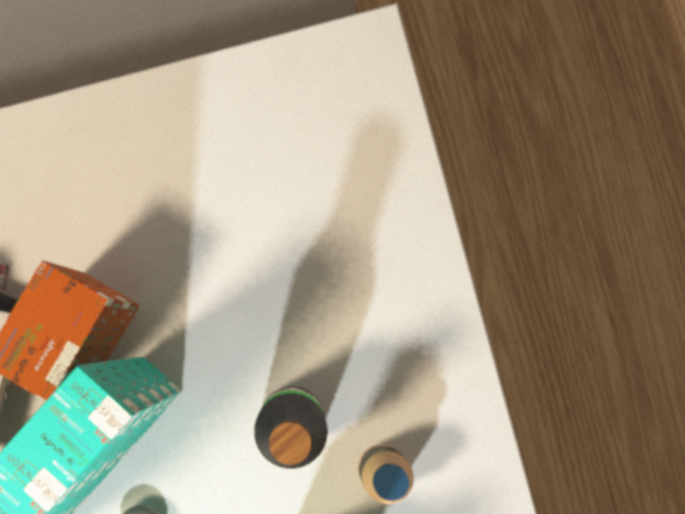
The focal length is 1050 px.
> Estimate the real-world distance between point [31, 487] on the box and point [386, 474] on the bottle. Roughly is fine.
roughly 0.32 m
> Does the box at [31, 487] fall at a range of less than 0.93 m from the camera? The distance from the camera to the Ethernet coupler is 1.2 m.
yep
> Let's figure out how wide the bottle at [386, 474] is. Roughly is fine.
roughly 0.04 m
